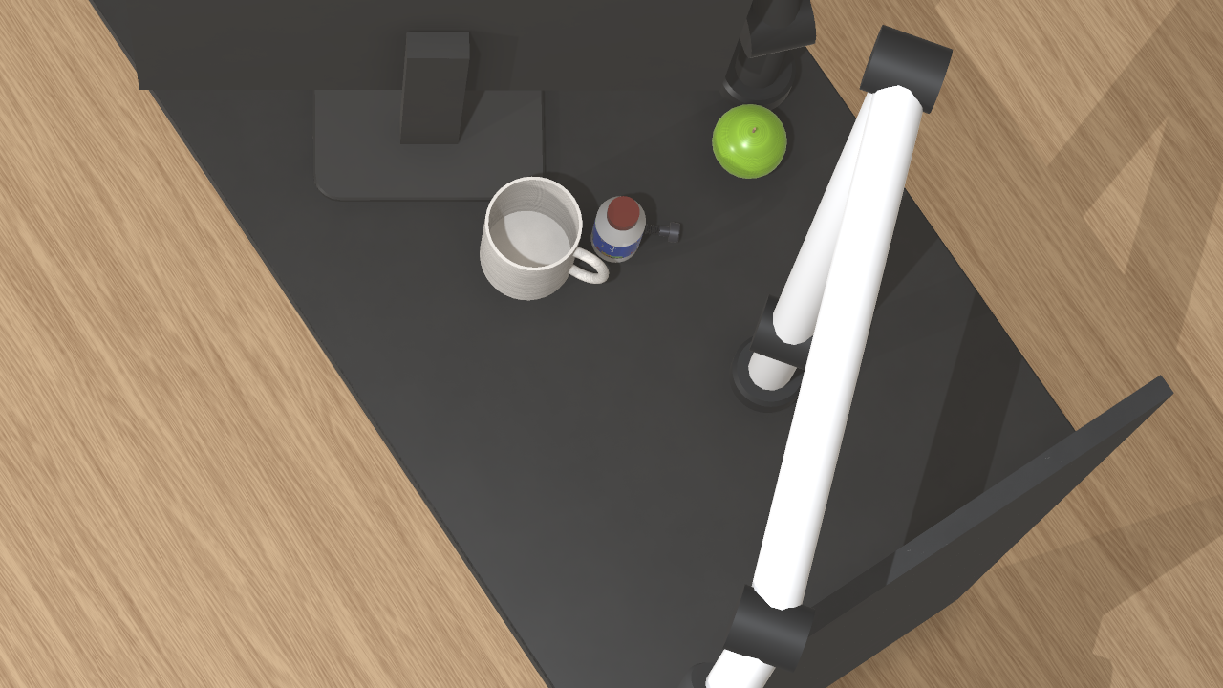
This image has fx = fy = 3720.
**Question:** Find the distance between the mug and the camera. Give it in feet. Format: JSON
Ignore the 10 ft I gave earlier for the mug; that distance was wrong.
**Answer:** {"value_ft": 12}

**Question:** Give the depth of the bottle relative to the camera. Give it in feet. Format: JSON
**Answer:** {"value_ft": 11}

